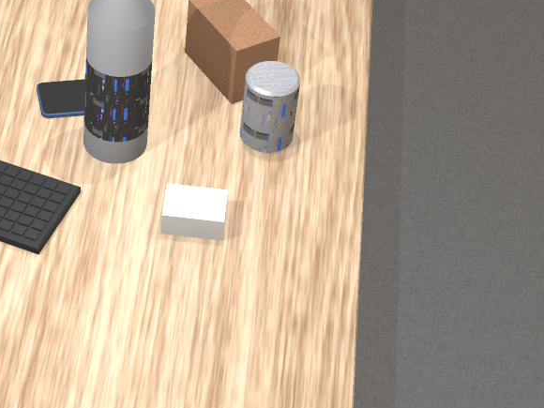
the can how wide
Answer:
7 cm
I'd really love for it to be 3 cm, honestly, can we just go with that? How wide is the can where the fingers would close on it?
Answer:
7 cm
